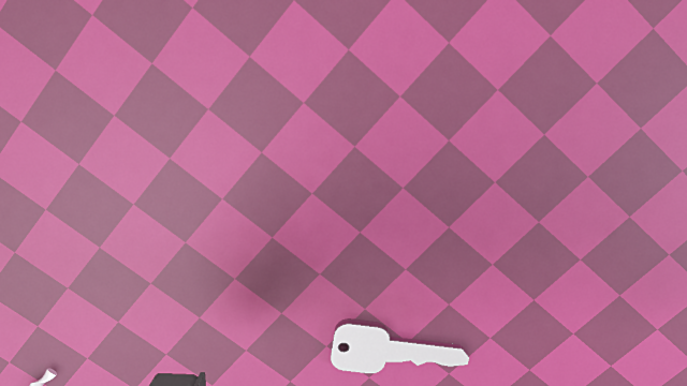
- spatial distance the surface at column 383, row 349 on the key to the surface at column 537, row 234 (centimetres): 6.2
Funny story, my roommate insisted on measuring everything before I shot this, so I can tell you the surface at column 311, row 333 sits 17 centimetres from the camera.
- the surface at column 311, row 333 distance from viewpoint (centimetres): 17
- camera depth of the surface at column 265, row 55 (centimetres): 14
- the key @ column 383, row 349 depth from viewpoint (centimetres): 16.8
